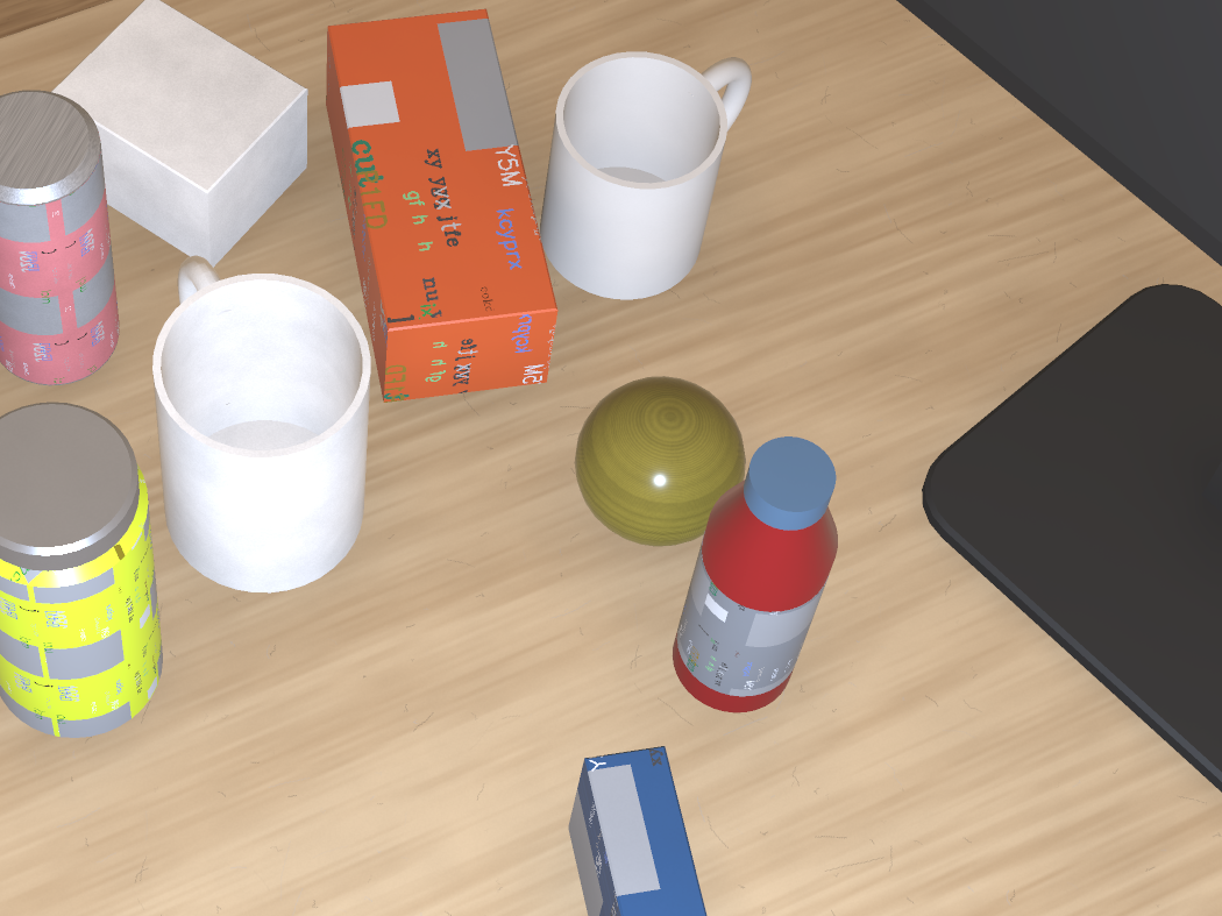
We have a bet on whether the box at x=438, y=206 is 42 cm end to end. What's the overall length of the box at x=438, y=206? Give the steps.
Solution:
Distance from the camera ≈ 110.1 cm
Edge pixels: (405, 18), (477, 390)
Span in pixels = sqrt((477 - 405)^2 + (390 - 18)^2) = 379 px
Focal length ≈ 2650 px
Actual span = distance from the camera * span in pixels / focal length = 110.1 * 379 / 2650 = 15.7 cm
